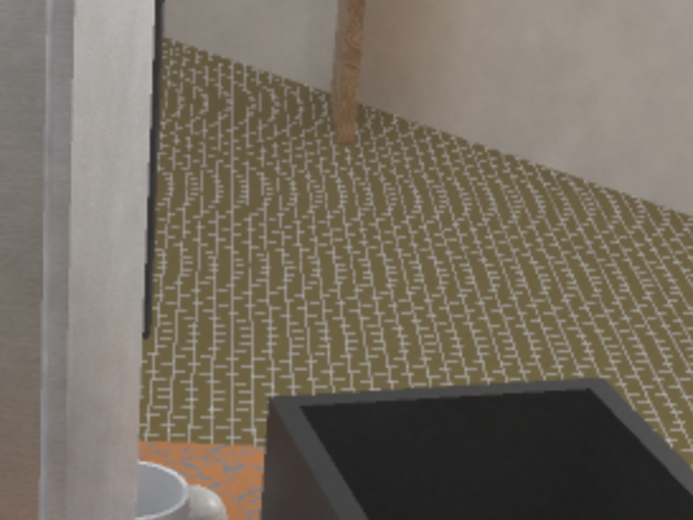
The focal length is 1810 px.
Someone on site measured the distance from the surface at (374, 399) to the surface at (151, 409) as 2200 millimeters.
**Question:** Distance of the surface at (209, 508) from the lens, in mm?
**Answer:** ~1327 millimeters

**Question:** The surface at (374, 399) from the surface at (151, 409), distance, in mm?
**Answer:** 2200 millimeters

